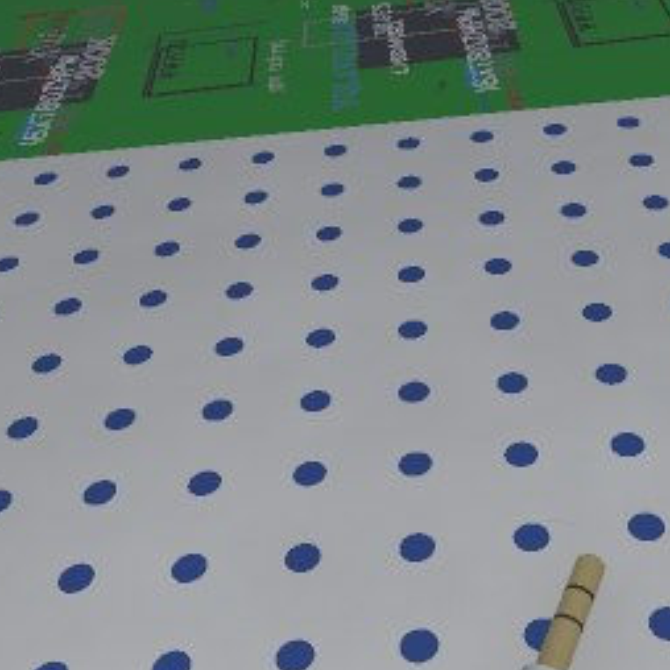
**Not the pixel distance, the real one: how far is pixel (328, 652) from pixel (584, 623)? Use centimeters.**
5.3 centimeters

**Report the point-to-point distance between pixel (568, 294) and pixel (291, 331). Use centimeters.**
7.9 centimeters

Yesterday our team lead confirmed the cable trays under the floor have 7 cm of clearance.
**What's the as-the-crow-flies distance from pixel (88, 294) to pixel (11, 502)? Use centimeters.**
8.3 centimeters

